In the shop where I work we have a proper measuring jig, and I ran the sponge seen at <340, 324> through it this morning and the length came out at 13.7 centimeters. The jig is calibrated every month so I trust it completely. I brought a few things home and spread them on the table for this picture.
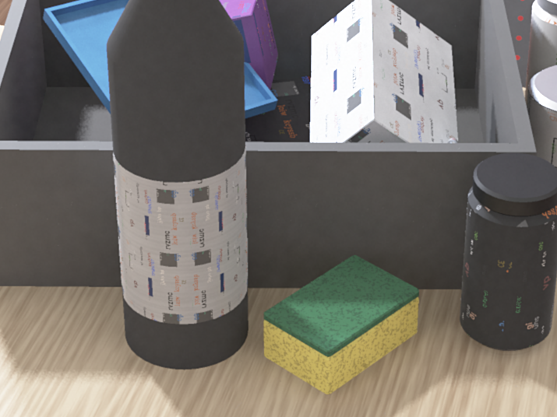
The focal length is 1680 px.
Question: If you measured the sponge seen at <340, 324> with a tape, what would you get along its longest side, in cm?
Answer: 13.7 centimeters.

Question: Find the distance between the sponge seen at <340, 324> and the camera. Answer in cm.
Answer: It's 148.9 centimeters away.

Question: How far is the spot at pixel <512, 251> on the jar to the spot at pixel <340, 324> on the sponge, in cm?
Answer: 16.4 centimeters

